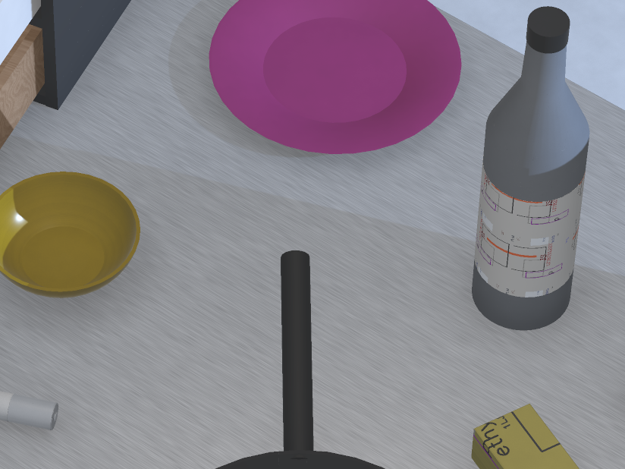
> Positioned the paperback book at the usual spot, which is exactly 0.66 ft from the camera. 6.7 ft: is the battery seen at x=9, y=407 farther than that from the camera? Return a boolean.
true
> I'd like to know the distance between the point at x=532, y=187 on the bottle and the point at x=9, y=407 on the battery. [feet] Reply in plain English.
Estimated: 1.4 ft.
